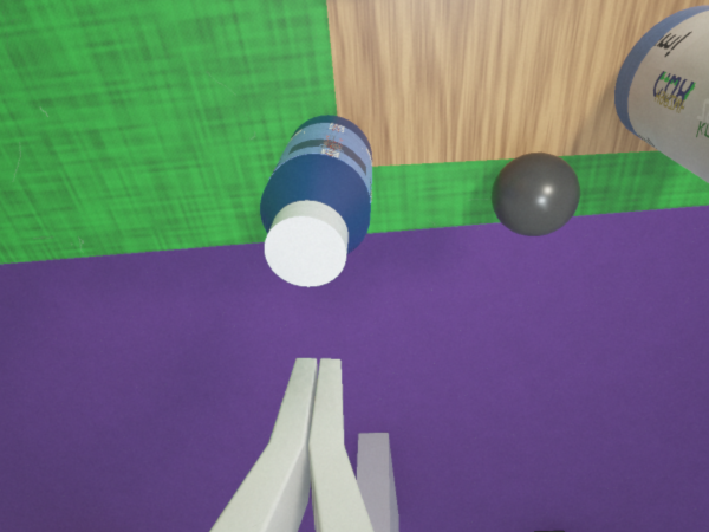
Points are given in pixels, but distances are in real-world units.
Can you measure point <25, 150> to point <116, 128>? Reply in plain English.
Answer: That's roughly 5.7 cm.
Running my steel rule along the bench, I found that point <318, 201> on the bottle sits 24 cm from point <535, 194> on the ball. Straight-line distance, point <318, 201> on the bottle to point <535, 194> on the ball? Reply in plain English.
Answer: 24 cm, going by the figure you gave.
